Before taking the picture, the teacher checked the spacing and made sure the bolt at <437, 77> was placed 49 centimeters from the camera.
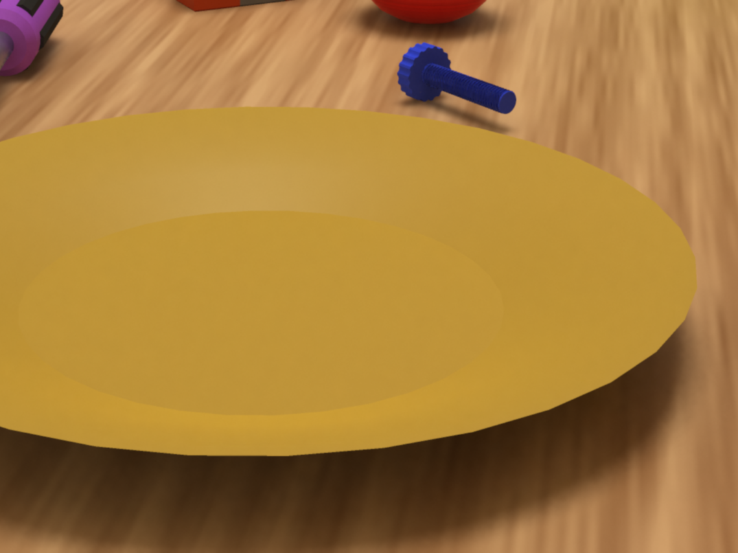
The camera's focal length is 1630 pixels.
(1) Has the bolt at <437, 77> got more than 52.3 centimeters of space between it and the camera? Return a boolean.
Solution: false
